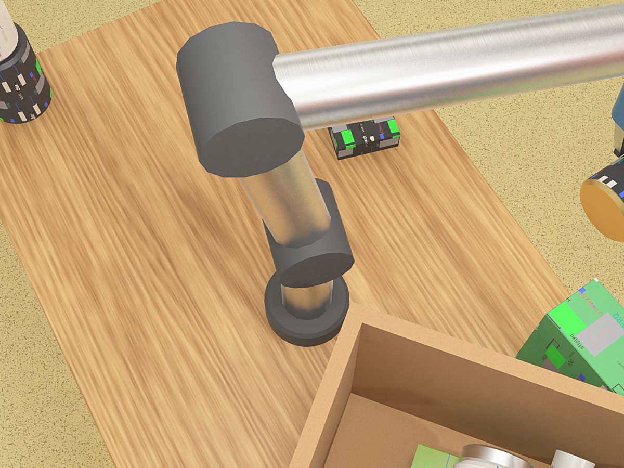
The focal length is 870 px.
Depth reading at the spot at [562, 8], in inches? It's roughly 75.4 inches from the lens.
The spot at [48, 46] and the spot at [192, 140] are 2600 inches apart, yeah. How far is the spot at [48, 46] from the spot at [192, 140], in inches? Roughly 38.9 inches. The 2600 inches figure must have the wrong number or unit.
